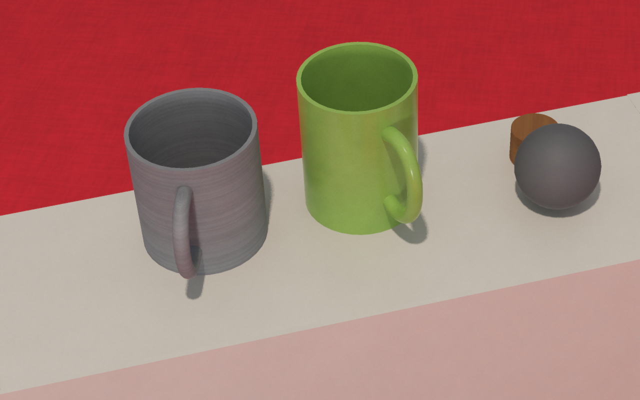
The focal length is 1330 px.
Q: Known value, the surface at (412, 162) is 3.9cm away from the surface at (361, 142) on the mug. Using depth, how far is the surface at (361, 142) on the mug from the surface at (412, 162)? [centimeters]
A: 3.9 centimetres
